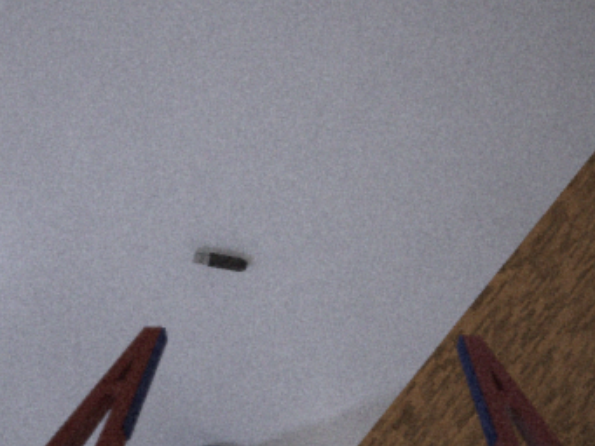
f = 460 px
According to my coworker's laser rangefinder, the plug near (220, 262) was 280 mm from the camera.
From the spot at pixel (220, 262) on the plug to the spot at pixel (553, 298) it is 1211 mm.
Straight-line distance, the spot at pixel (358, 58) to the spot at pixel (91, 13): 146 mm.
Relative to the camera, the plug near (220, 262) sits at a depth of 280 mm.
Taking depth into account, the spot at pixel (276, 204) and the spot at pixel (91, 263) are 111 mm apart.
